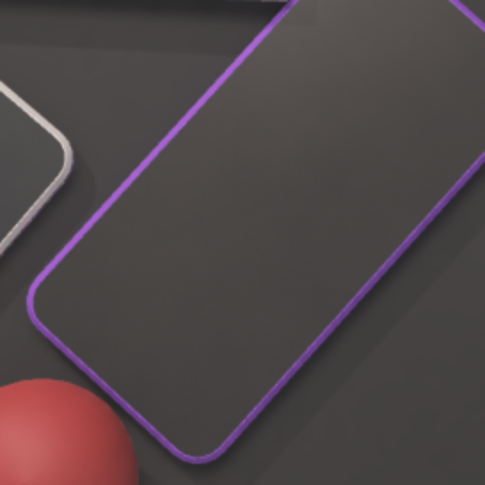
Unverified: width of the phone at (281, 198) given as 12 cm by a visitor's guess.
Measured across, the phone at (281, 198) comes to 7.6 cm.
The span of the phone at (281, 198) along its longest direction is 15.8 cm.
